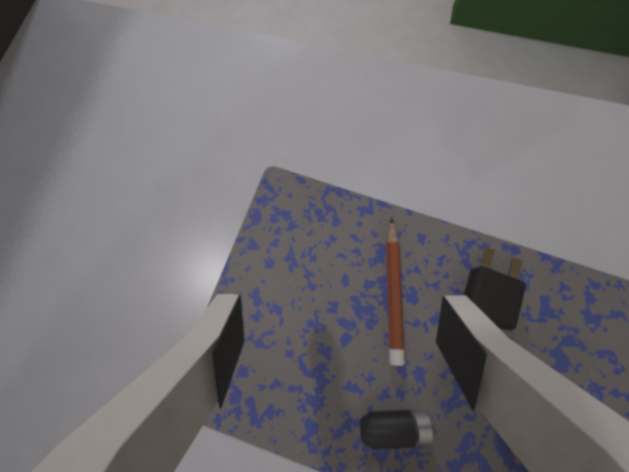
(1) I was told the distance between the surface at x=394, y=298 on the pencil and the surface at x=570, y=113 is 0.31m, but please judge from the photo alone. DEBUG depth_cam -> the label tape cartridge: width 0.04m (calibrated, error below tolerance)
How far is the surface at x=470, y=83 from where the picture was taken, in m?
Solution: ~0.29m
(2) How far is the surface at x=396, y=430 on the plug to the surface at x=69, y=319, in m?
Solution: ~0.25m
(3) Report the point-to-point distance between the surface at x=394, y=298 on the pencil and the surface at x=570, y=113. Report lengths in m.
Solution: ~0.24m
